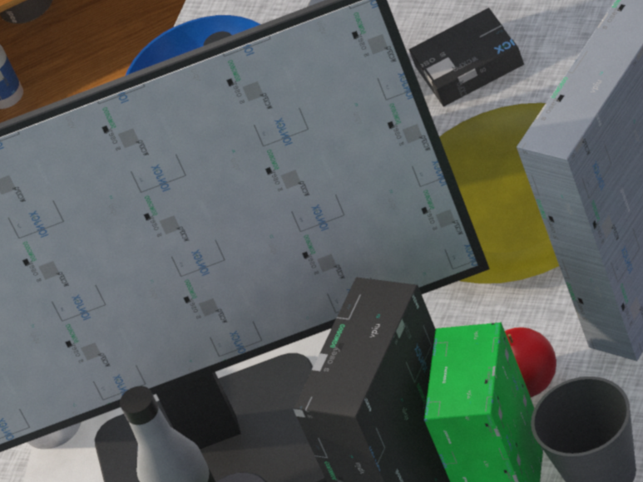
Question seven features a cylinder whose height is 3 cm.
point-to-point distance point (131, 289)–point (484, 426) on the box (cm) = 34
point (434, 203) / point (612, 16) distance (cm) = 23
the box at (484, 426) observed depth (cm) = 314
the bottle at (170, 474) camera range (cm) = 319
